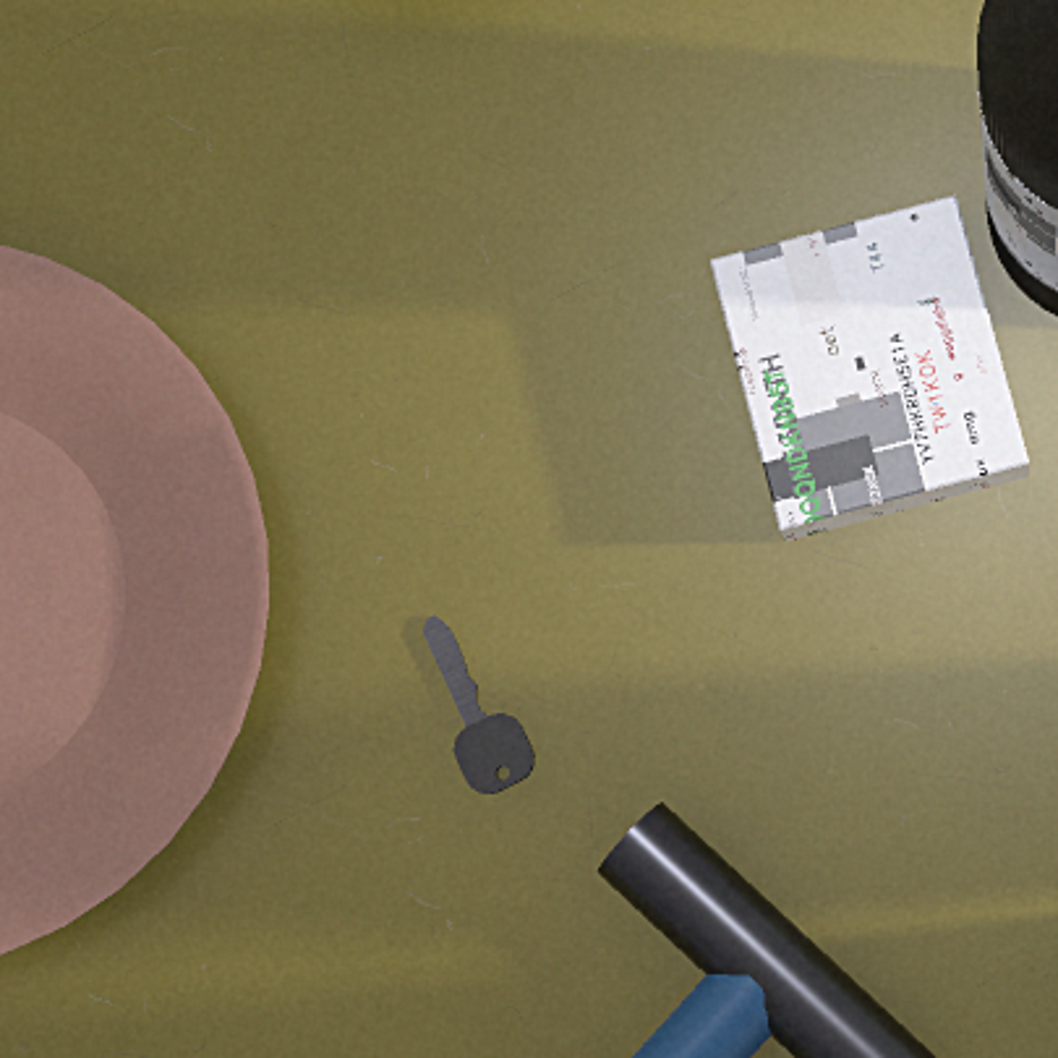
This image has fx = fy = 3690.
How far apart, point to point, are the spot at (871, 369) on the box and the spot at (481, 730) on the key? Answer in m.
0.153 m
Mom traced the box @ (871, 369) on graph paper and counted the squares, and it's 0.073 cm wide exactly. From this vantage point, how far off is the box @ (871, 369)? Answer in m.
1.061 m
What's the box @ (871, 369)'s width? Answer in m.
Roughly 0.073 m. The 0.073 cm figure must have the wrong number or unit.
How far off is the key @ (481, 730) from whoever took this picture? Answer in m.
1.066 m
